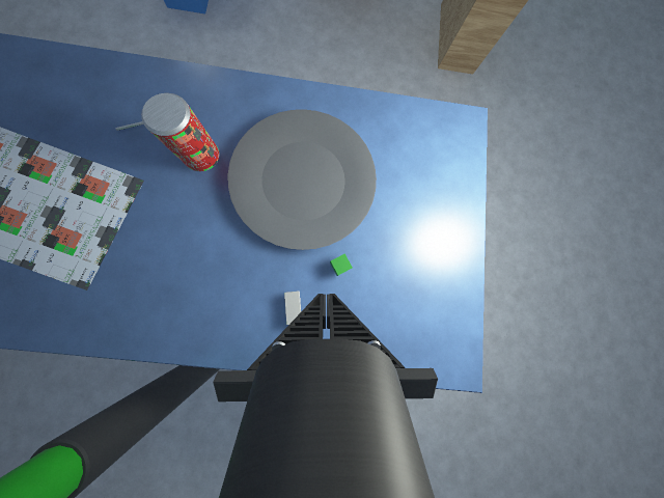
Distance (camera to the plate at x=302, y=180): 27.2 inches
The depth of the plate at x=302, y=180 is 27.2 inches.
